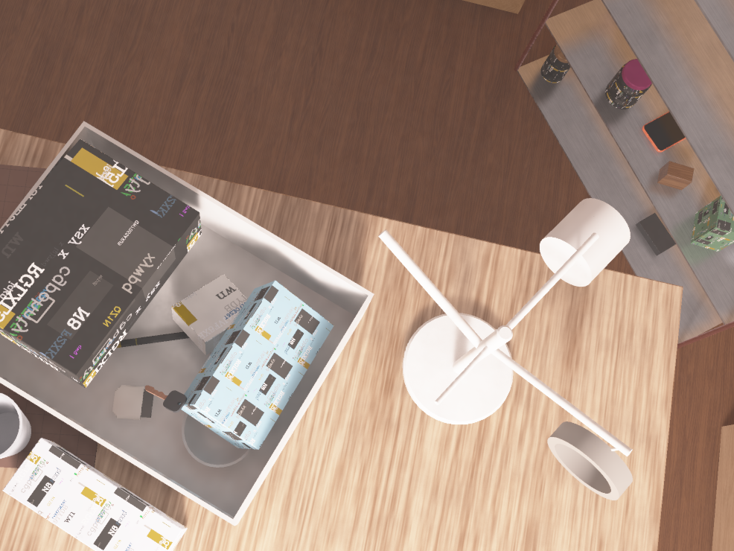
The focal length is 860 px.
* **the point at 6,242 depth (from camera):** 93.3 cm
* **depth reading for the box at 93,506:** 95.4 cm
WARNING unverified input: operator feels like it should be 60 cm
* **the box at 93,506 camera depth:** 95.4 cm
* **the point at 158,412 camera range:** 104.9 cm
